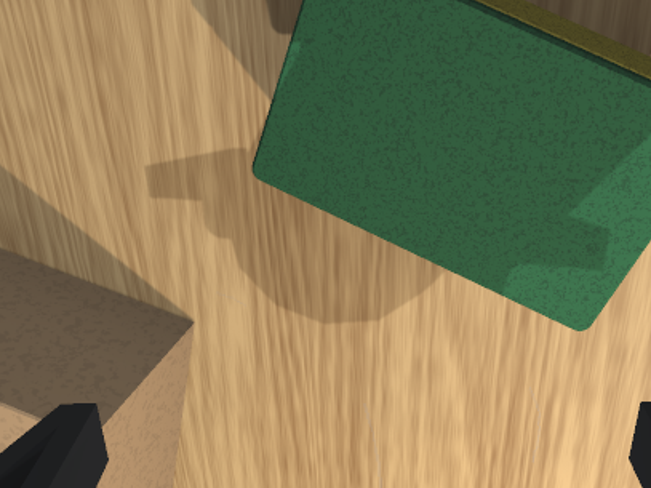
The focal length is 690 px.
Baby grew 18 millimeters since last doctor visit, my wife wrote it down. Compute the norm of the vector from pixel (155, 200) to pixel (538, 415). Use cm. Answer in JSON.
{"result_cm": 17.4}

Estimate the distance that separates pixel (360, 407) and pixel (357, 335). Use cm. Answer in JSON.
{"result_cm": 3.7}

